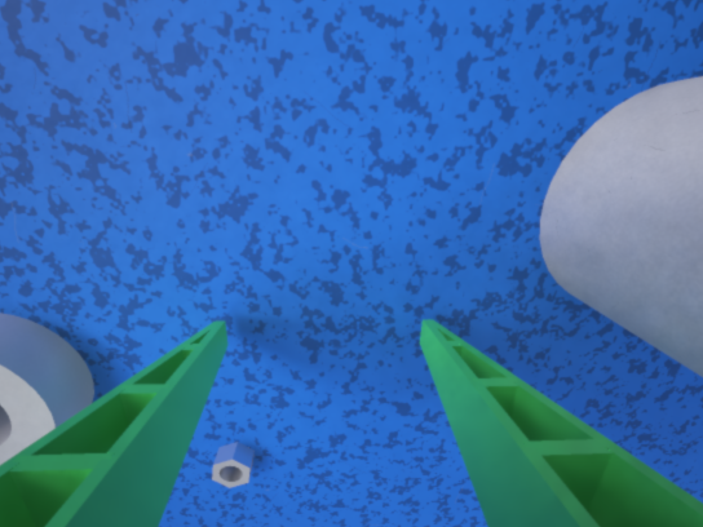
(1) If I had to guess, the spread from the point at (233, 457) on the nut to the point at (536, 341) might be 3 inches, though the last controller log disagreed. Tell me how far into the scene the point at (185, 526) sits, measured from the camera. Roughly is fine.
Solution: In camera coordinates, the point at (185, 526) has a depth of 6 inches.
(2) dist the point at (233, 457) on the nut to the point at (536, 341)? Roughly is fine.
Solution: Going straight from the point at (233, 457) on the nut to the point at (536, 341) covers 5 inches.
